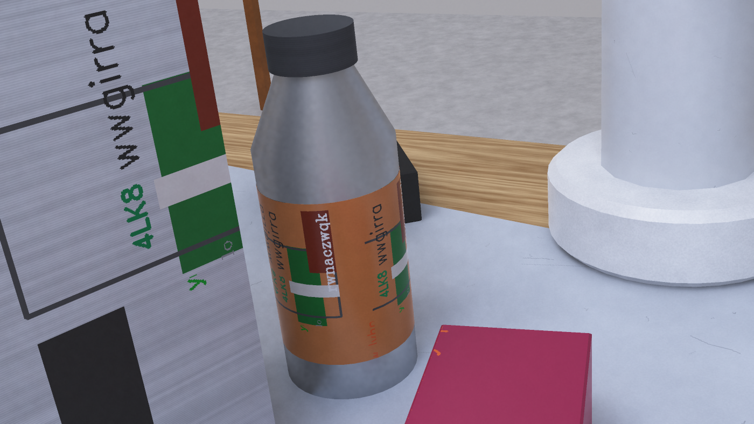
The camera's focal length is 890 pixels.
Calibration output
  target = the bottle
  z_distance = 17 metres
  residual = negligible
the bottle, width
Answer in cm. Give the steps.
17 metres can't be right, so I'll go by the picture.
Distance from the camera ≈ 30.6 cm
Endpoints: (262, 218), (402, 195)
Span in pixels = √((402 - 262)² + (218 - 195)²) = 142 px
True span = distance from the camera · span in pixels / focal length = 30.6 · 142 / 890 = 4.9 cm
